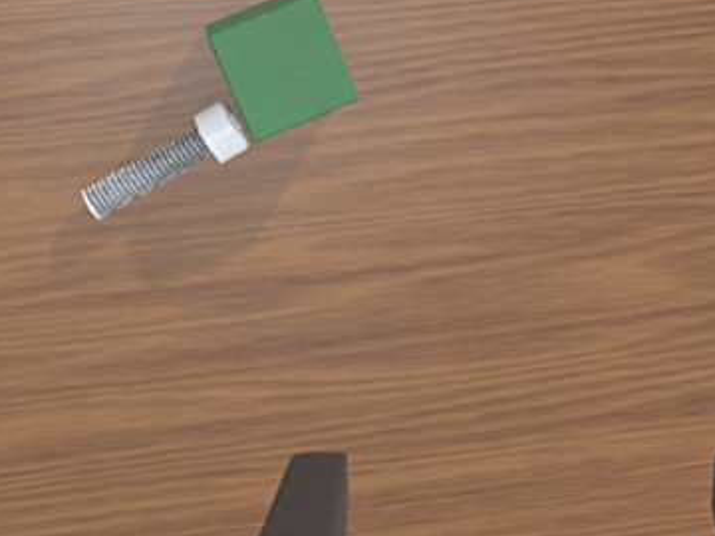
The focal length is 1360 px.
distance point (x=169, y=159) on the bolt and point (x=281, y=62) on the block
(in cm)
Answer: 4.7
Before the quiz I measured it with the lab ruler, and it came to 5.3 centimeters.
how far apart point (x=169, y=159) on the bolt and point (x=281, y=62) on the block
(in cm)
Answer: 5.3
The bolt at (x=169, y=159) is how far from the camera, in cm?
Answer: 43.4
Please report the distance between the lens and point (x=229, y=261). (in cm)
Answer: 45.8
